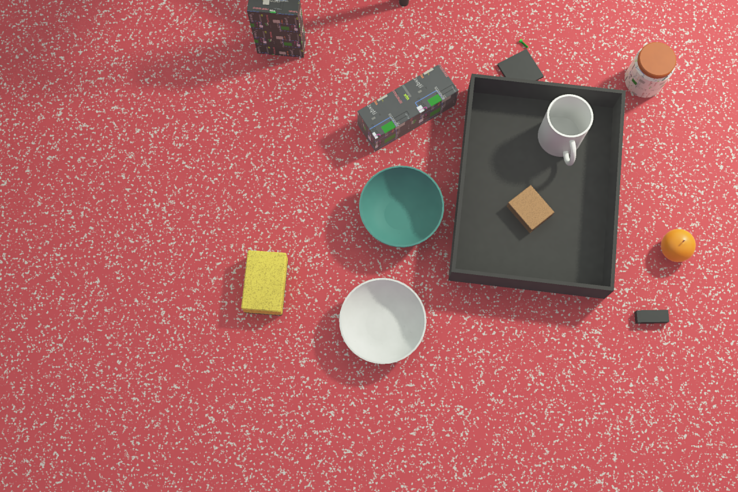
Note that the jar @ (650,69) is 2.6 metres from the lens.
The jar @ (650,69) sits 2.6 metres from the camera.
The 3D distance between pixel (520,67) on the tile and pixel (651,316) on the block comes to 0.78 metres.
